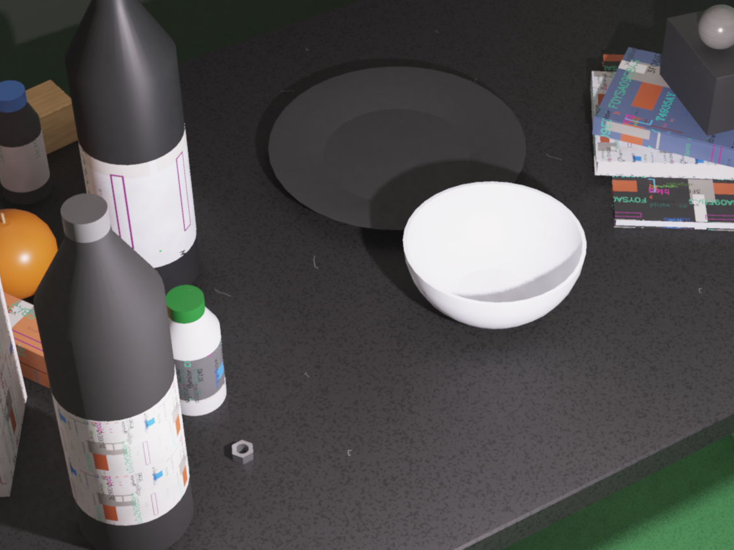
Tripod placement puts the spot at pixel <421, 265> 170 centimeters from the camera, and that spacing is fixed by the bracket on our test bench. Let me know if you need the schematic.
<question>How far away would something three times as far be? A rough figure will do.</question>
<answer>That would be 510 centimeters.</answer>
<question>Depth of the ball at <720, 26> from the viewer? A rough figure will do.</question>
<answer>Depth: 175 centimeters.</answer>
